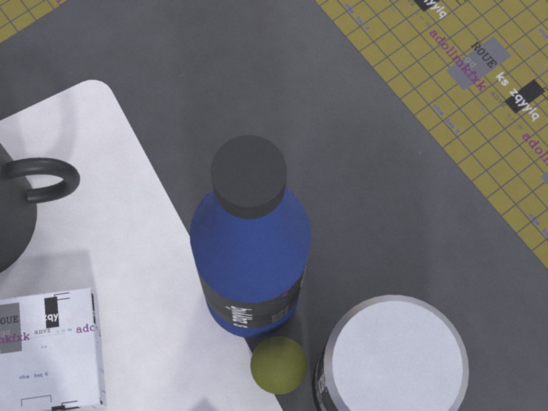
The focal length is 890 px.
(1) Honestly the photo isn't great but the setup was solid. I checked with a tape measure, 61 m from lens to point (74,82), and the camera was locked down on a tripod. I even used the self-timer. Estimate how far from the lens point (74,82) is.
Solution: About 61.4 cm, going by the photo. Is 61 m a typo?
